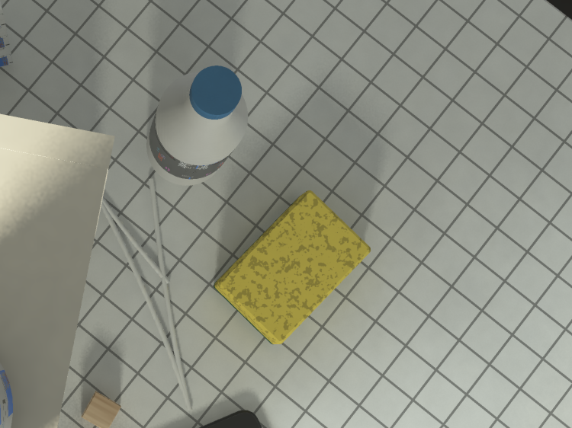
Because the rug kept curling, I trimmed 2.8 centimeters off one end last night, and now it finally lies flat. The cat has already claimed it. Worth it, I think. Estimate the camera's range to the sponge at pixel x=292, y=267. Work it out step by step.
True size: about 10.0 cm
Endpoints: (244, 317), (340, 218)
Size in the image = sqrt((340 - 244)^2 + (317 - 218)^2) = 138 px
Focal length: about 1440 px
Distance = focal length * true size / size in the image = 1440 * 10.0 / 138 = 104.3 cm
